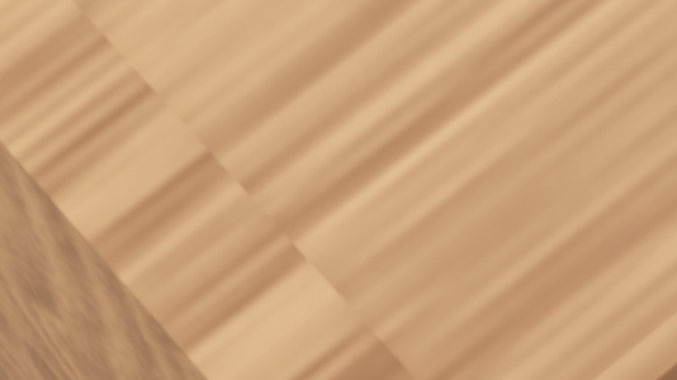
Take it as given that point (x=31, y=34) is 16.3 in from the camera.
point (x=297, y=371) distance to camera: 15.4 in.
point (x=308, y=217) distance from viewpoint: 15.7 in.
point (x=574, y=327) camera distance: 15.3 in.
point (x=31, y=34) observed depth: 16.3 in.
